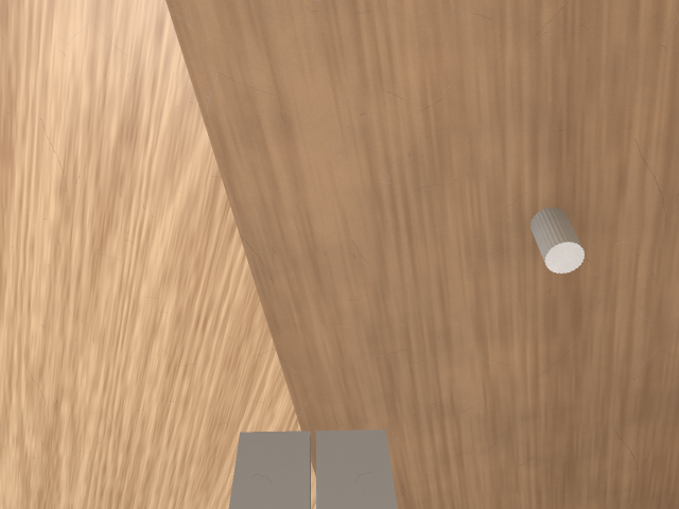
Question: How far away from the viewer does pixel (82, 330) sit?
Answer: 40 centimetres.

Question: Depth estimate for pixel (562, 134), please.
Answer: 32.9 centimetres.

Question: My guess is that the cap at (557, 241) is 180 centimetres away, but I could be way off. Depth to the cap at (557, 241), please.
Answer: 33 centimetres.

